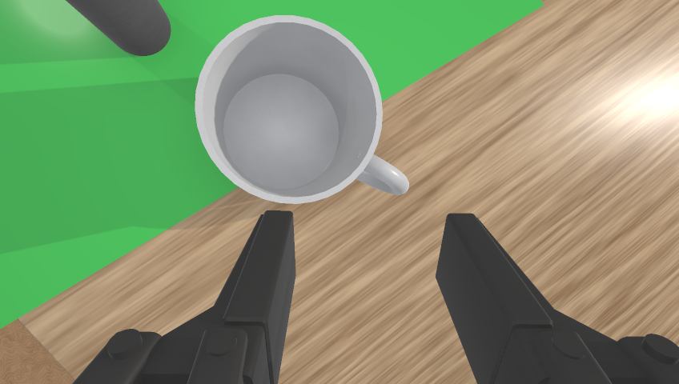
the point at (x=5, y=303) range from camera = 0.199 m
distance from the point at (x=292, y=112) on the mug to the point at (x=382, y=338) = 0.18 m
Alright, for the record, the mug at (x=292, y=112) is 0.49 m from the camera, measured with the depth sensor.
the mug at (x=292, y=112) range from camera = 0.49 m
